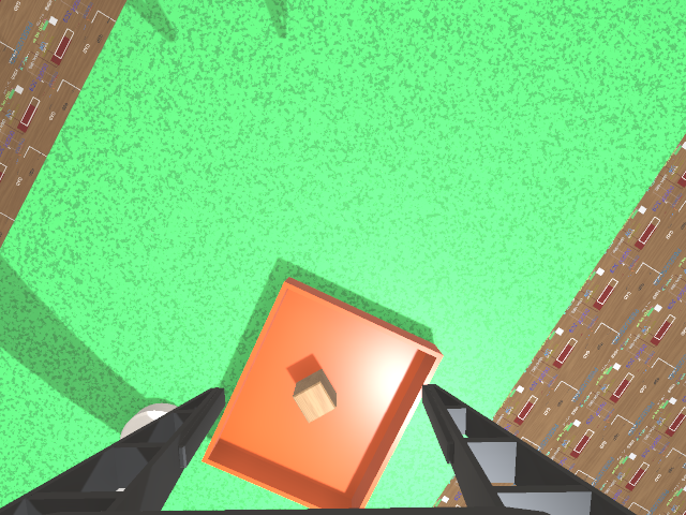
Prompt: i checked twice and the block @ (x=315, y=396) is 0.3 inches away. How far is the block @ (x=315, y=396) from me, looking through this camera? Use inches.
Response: That 0.3 inches doesn't fit this picture. I'd estimate 14.8 inches.

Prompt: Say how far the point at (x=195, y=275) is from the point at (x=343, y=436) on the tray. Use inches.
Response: 10.8 inches

